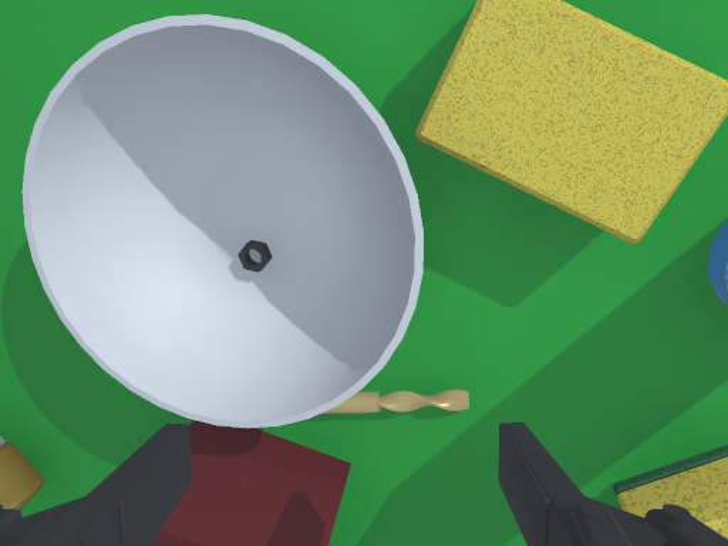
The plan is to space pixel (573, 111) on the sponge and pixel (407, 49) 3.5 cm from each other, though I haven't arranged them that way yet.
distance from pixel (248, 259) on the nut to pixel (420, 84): 11 cm
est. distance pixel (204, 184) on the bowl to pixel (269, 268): 4.9 cm
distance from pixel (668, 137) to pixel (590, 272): 6.9 cm
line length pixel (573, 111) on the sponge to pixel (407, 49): 7.3 cm
